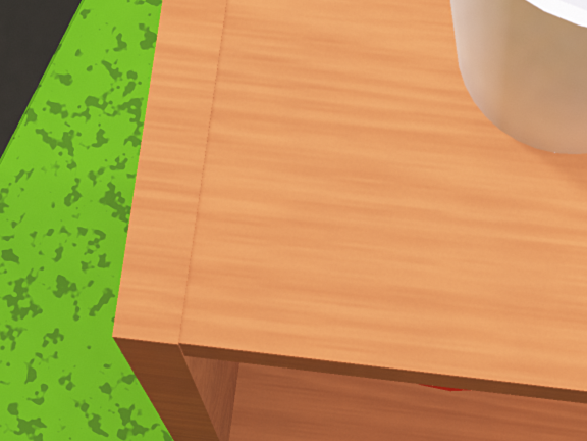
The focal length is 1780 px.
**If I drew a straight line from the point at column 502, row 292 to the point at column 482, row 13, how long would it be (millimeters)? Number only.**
92

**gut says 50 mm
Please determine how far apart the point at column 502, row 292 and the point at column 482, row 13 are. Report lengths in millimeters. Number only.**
92

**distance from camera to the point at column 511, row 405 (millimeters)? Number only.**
634

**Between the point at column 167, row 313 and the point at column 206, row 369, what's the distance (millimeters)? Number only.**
80

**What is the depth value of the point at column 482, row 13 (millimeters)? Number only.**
376

